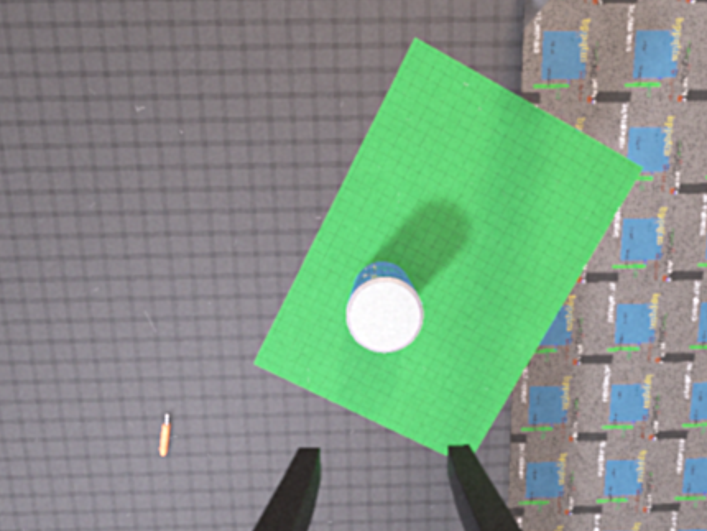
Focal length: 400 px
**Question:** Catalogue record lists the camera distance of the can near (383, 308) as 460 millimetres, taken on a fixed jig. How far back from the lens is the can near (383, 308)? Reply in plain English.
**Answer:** 460 millimetres, as you mentioned.

